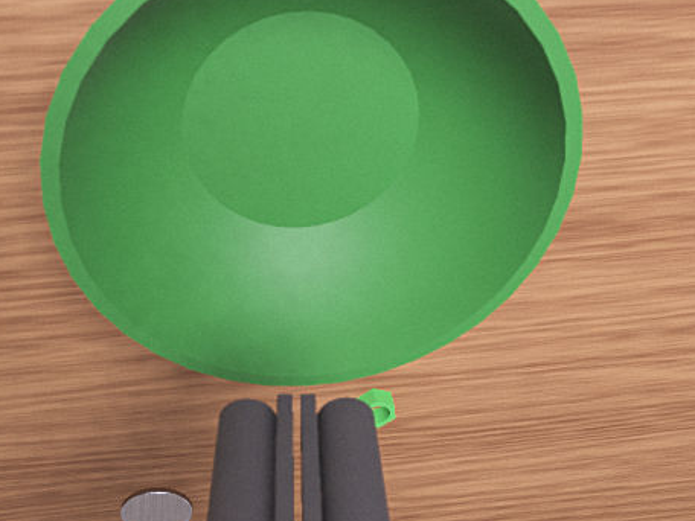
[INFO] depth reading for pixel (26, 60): 5.4 inches
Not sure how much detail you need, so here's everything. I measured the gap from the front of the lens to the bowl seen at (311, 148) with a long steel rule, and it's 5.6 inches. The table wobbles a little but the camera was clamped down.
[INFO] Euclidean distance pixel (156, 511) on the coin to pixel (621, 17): 6.6 inches
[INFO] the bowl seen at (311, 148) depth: 5.6 inches
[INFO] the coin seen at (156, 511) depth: 8.1 inches
